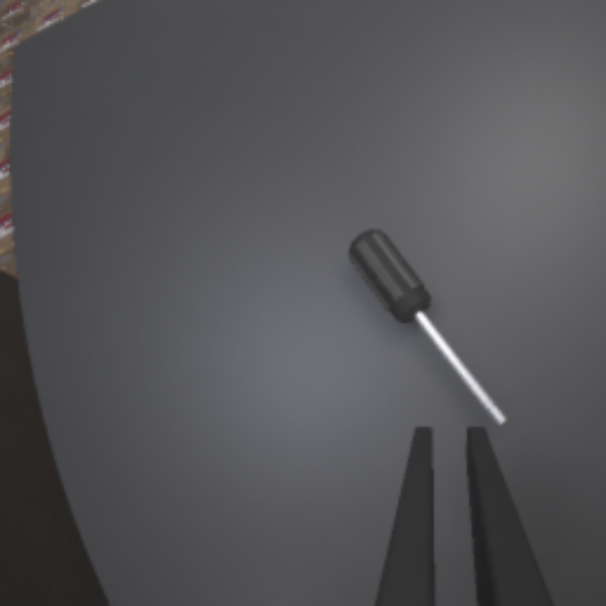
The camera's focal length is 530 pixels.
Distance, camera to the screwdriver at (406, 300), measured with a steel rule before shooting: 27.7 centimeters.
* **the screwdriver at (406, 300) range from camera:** 27.7 centimeters
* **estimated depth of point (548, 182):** 30 centimeters
